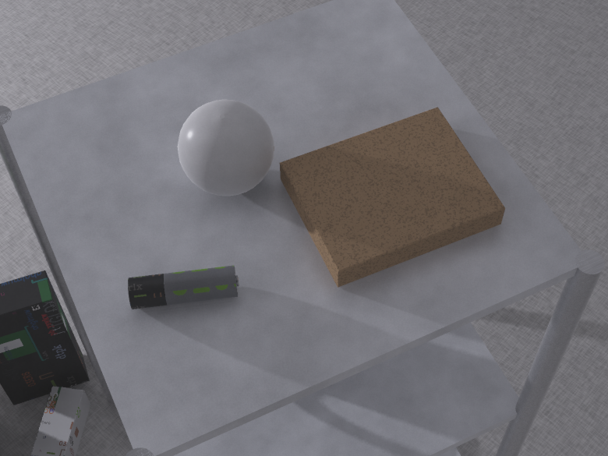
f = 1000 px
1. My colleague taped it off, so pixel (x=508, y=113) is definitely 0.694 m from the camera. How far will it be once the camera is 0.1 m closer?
0.594 m
